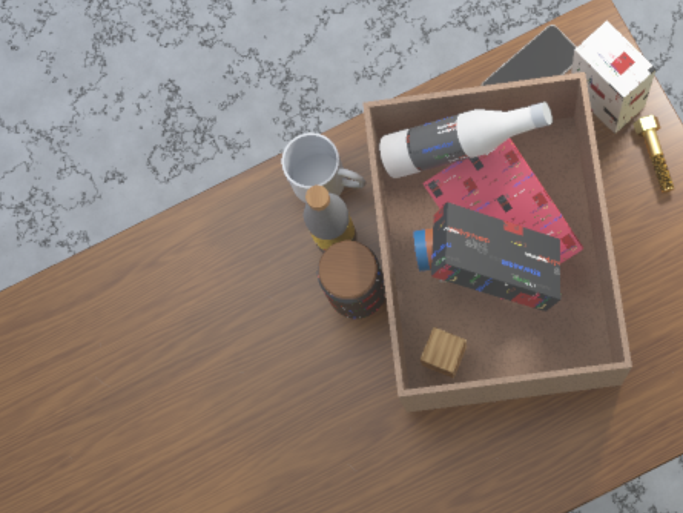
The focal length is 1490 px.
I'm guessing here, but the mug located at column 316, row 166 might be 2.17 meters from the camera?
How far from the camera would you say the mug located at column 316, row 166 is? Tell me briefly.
Somewhere near 2.16 meters.
